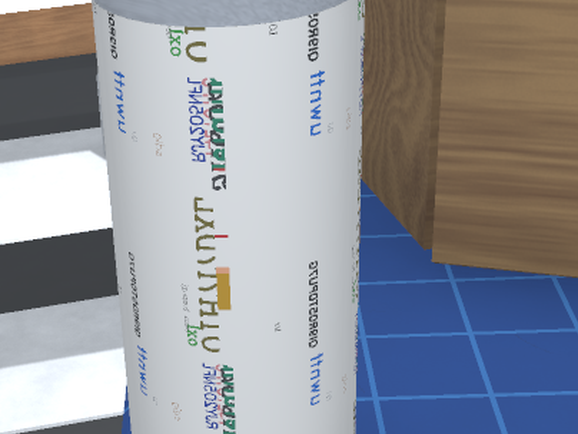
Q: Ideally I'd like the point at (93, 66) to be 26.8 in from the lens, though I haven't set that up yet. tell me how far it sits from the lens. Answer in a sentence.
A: In camera coordinates, the point at (93, 66) has a depth of 105.5 in.
